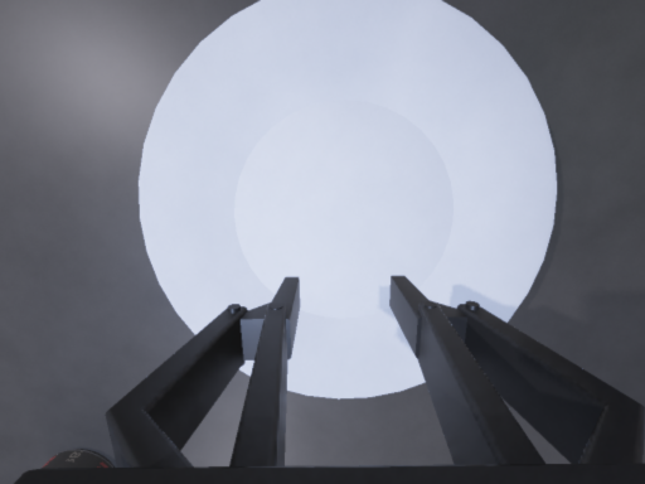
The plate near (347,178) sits 0.195 m from the camera.
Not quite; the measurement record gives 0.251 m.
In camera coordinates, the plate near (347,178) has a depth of 0.251 m.
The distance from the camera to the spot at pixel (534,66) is 0.234 m.
